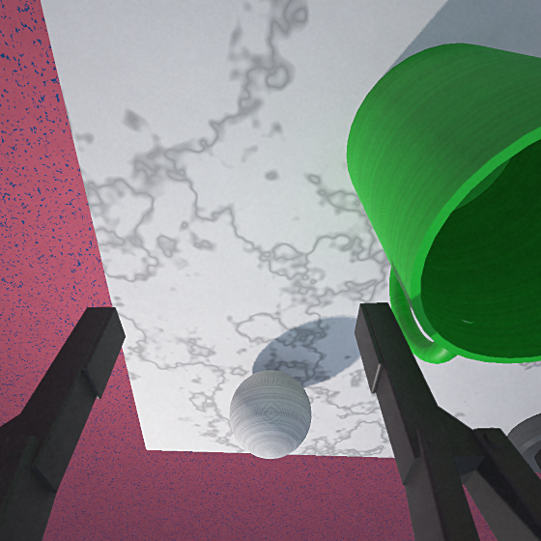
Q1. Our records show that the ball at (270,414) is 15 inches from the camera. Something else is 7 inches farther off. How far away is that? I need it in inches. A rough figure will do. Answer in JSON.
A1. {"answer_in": 22}

